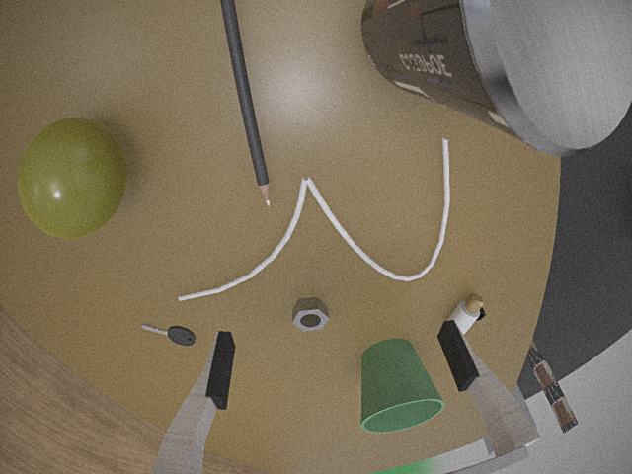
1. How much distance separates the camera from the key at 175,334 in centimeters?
The key at 175,334 sits about 24.7 cm away.
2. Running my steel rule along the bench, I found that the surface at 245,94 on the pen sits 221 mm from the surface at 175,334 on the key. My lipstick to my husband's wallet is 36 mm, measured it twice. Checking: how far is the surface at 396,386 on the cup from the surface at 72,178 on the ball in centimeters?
26.5 cm
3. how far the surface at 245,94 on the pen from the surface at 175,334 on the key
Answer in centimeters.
According to the information above, 22.1 cm.
